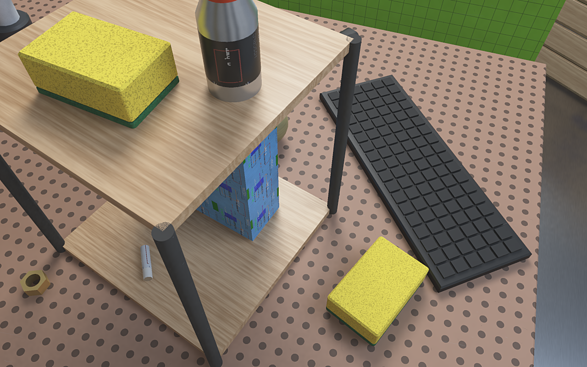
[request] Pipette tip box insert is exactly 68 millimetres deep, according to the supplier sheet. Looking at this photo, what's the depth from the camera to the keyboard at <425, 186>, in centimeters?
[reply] 63 cm.
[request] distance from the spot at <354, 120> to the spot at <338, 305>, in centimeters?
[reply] 30 cm.
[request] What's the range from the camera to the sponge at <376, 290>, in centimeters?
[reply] 52.2 cm.
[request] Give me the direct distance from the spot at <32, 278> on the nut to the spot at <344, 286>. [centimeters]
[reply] 36.7 cm.
